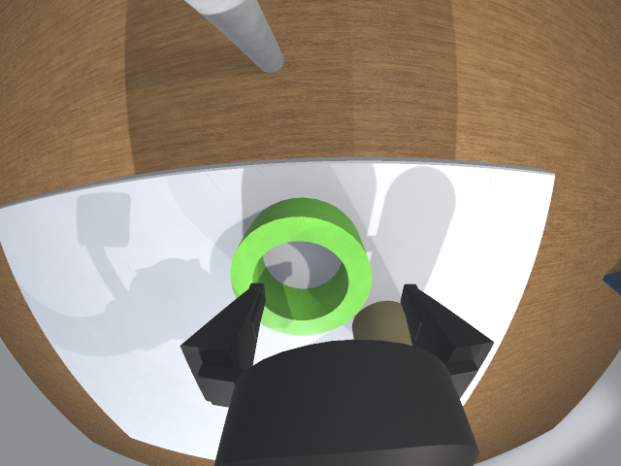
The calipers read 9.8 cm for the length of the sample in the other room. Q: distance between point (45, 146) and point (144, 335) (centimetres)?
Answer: About 137.7 cm, straight-line.
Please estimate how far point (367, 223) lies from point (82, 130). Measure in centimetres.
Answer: roughly 129.9 cm
